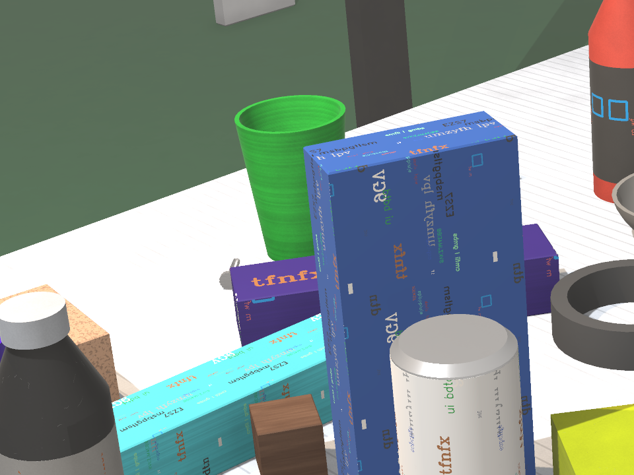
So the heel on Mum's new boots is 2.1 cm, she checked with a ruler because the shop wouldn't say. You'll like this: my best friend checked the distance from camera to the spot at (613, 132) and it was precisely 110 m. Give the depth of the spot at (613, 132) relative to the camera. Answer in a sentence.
I think there's been a mix-up: it looks like 113.1 cm, not 110 m.
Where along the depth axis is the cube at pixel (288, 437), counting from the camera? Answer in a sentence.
That's 85.1 cm.
